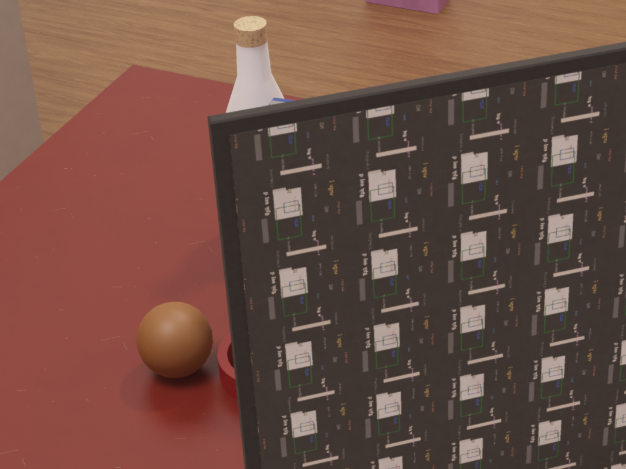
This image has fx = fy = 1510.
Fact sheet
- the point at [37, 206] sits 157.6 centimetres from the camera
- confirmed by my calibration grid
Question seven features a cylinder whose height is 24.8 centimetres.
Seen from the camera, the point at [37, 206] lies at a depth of 157.6 centimetres.
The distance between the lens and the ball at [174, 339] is 129.7 centimetres.
